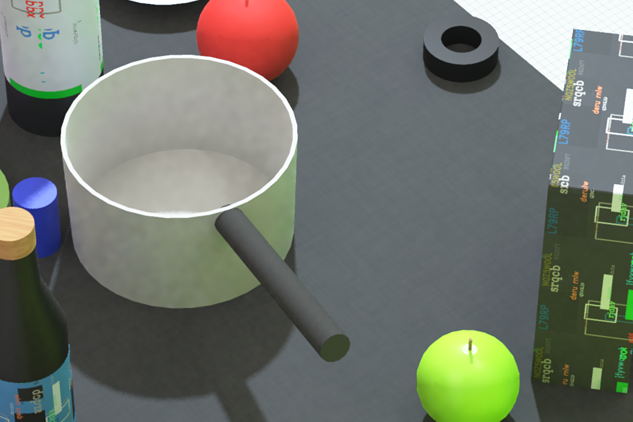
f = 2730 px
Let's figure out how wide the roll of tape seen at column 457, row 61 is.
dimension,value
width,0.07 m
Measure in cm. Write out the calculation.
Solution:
Physical size = 7.0 cm (your figure)
Answer: 7.0 cm
